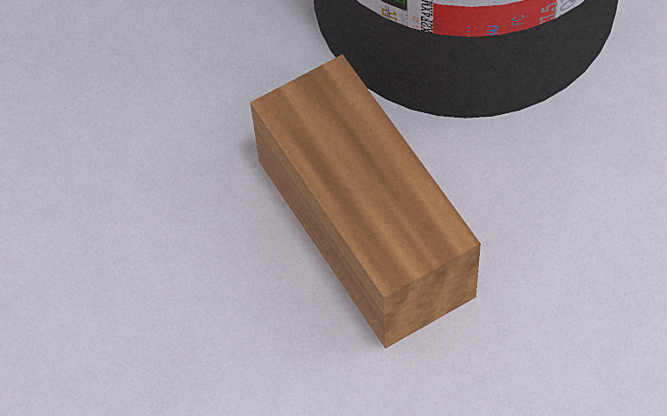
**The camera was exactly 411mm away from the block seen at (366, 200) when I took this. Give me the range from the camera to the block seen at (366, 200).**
411mm

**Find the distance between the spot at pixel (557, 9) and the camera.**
420mm

